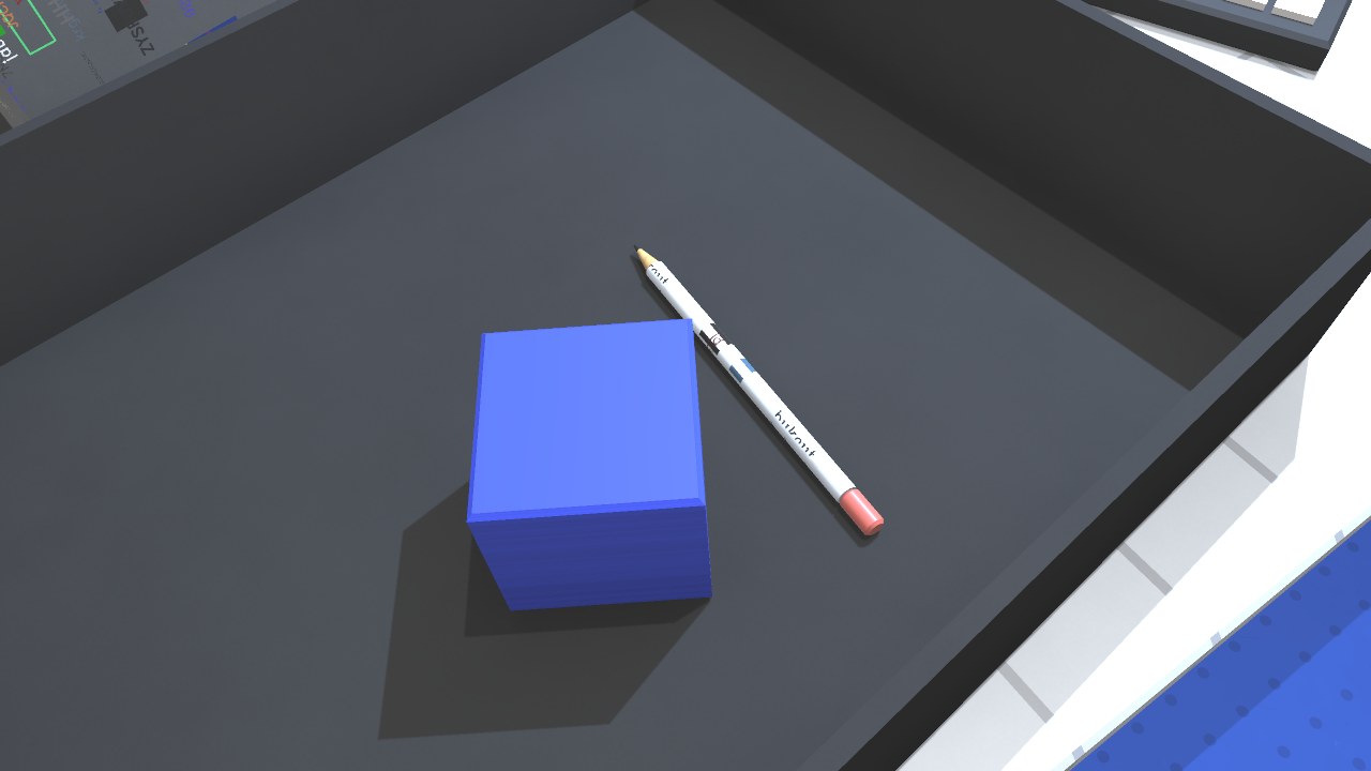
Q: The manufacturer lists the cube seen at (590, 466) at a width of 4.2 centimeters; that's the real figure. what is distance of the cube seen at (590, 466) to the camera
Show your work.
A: True size = 4.2 cm, as given
Edges: (470, 473), (702, 457)
Size in pixels = √((702 - 470)² + (473 - 457)²) = 233 px
Focal length ≈ 1020 px
Distance = focal length · true size / size in pixels = 1020 · 4.2 / 233 = 18.4 cm
